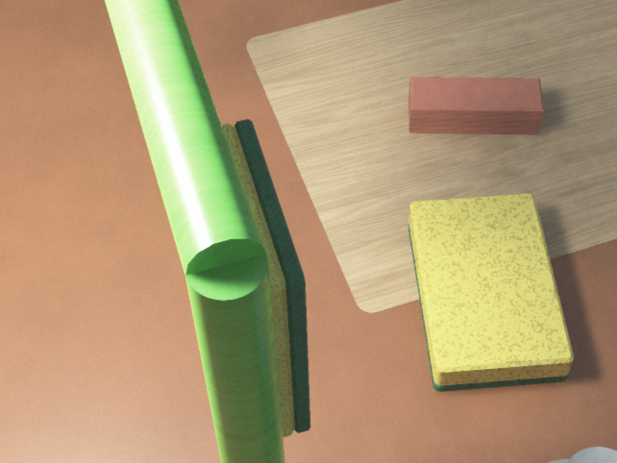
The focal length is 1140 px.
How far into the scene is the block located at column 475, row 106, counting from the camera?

around 71.6 centimeters

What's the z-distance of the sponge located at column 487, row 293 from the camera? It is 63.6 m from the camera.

It looks closer to 63.6 centimeters, so I'd double-check that 63.6 m.

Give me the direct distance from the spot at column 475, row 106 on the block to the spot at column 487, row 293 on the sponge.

around 13.9 centimeters

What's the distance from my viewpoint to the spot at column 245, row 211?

around 32.8 centimeters

